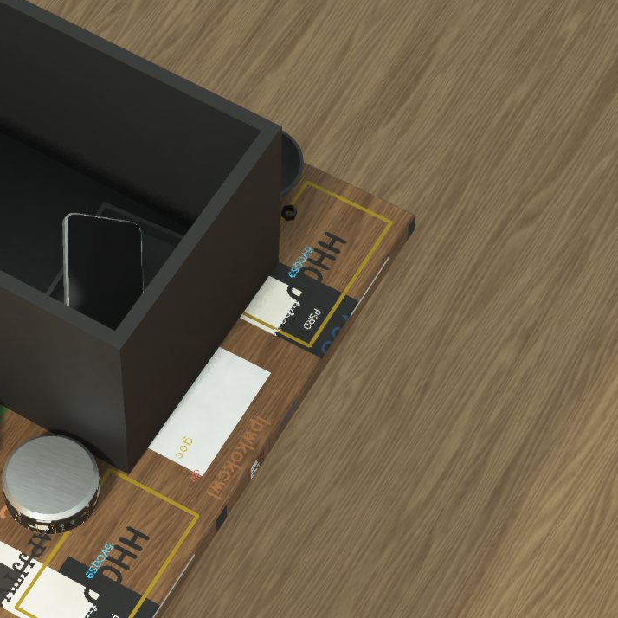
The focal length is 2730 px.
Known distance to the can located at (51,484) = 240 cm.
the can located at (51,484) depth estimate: 240 cm
